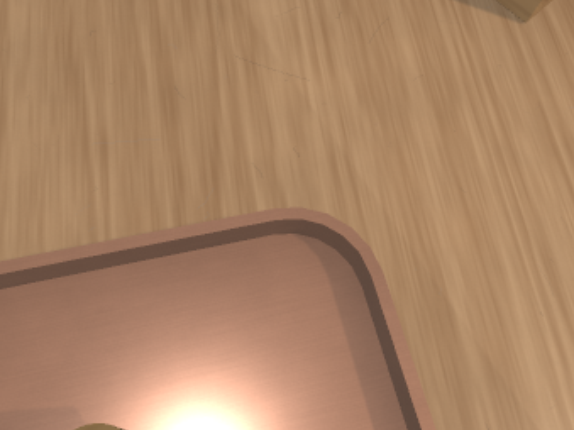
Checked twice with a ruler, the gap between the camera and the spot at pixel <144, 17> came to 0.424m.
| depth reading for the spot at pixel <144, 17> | 0.424m |
